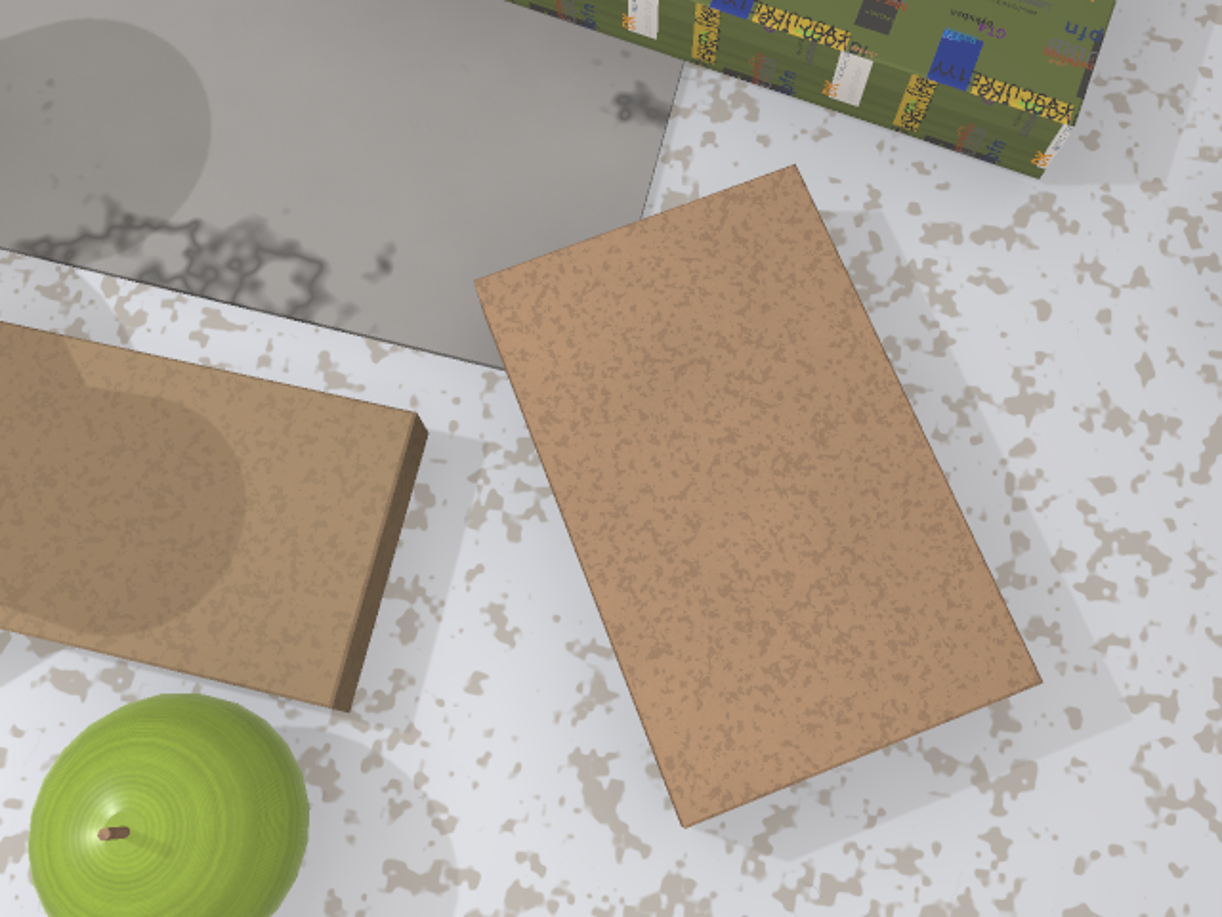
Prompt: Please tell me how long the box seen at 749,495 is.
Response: 14.8 cm

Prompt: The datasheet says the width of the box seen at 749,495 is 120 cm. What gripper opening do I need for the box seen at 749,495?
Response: About 9.3 cm, going by the photo. Is 120 cm a typo?

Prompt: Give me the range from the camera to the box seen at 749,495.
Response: 29.8 cm

